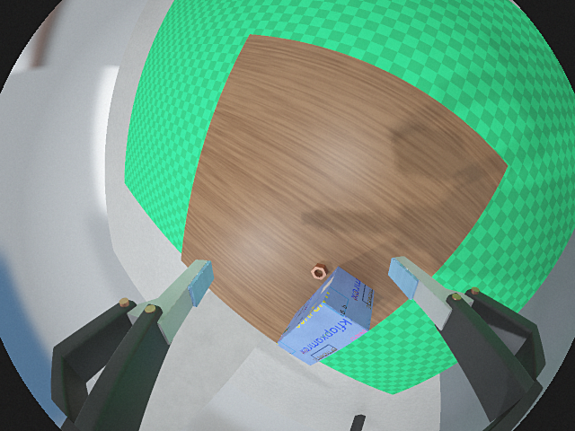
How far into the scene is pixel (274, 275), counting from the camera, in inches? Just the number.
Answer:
9.8
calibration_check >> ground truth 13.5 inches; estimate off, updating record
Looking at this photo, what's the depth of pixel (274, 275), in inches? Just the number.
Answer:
13.5
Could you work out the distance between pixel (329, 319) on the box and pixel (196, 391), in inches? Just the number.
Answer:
88.6
